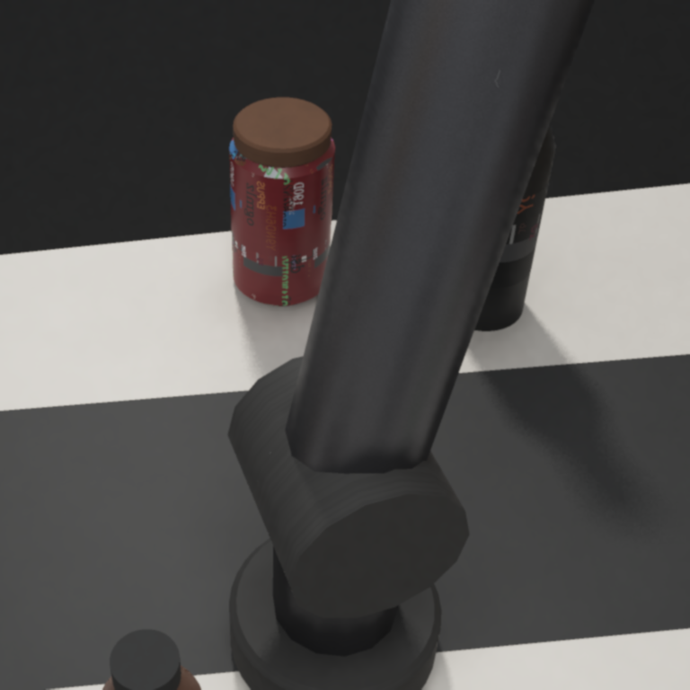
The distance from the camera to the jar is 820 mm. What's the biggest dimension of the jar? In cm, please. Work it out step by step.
Distance from the camera = 82.0 cm (as stated)
Endpoints: (282, 97), (282, 305)
Size in the image = 305 − 97 = 208 px
Focal length ≈ 1180 px
True size = distance from the camera × size in the image ÷ focal length = 82.0 × 208 ÷ 1180 = 14.5 cm
